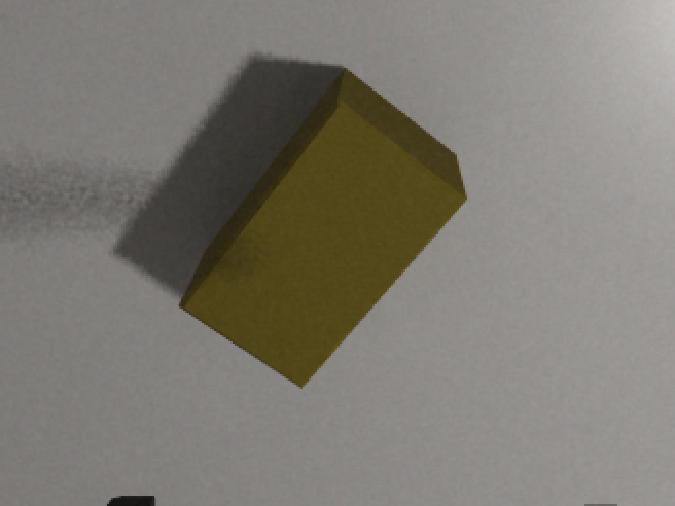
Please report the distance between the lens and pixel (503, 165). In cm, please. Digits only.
28.5
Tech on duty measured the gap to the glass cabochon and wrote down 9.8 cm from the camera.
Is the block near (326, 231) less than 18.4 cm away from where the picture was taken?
no
